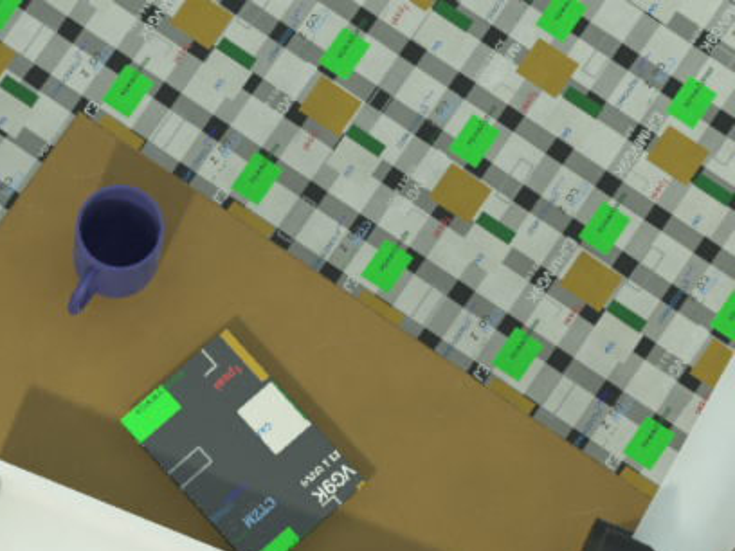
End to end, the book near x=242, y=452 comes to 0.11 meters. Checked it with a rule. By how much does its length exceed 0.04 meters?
That would be 0.07 meters.

